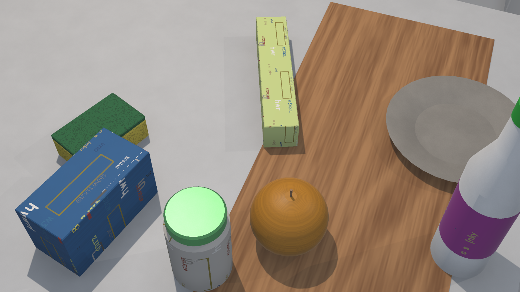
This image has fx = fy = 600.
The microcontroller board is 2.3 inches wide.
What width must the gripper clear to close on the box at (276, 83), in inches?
About 1.7 inches.
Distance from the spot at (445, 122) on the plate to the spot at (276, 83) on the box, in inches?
About 8.6 inches.
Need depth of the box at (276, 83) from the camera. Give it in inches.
About 29.2 inches.
